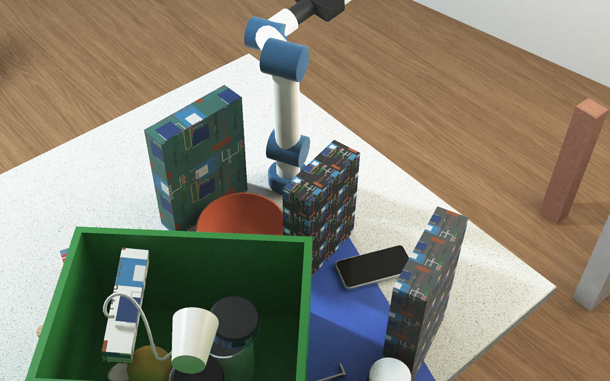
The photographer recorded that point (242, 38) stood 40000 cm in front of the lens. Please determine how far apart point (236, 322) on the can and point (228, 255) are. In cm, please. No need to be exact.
about 12 cm

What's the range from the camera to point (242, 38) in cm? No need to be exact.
Roughly 352 cm. The 40000 cm figure must have the wrong number or unit.

